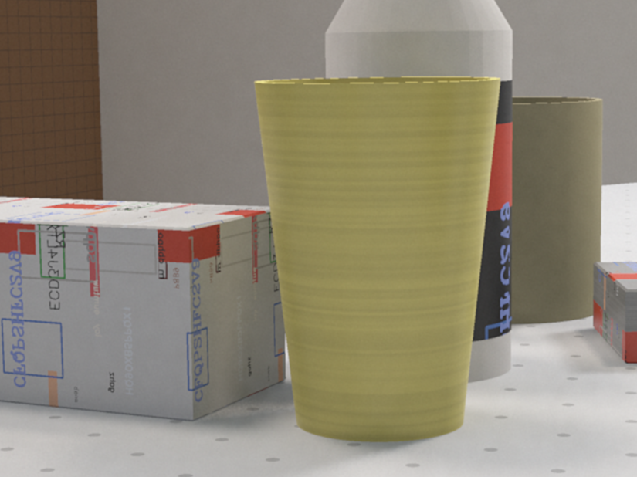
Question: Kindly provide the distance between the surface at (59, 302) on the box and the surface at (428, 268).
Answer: 135 millimetres.

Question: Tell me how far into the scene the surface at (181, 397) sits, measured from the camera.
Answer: 518 millimetres.

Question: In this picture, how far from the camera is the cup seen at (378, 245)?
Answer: 474 millimetres.

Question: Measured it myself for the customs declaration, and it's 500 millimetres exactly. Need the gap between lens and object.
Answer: 500 millimetres.

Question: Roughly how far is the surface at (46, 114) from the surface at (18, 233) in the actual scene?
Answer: 4530 millimetres.

